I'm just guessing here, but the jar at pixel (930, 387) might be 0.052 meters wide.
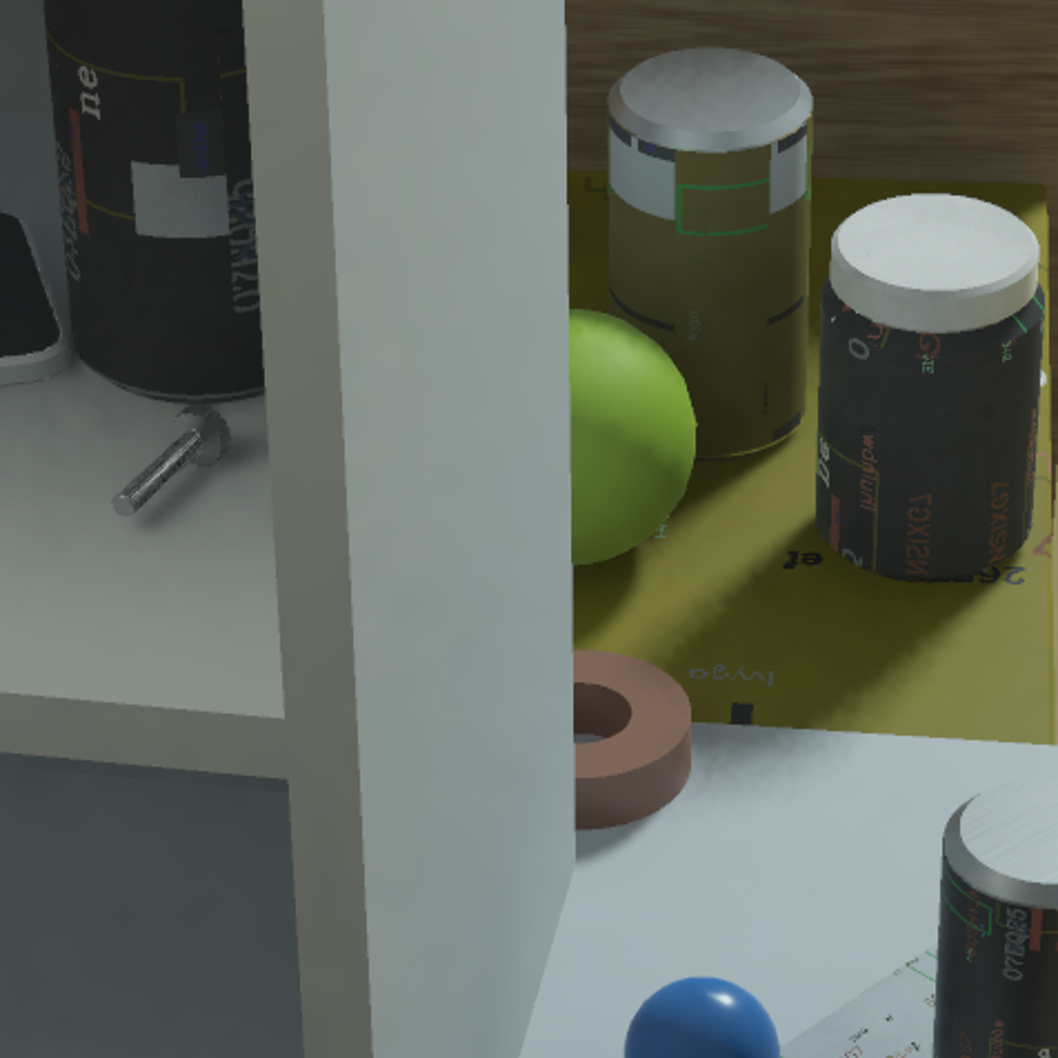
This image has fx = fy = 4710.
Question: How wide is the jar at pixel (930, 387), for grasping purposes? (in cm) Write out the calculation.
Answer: Depth ~ 147.6 cm
Edges: (818, 384), (1038, 391)
Apparent span = sqrt((1038 - 818)**2 + (391 - 384)**2) = 220 px
True span = depth * apparent span / focal length = 147.6 * 220 / 4710 = 6.9 cm
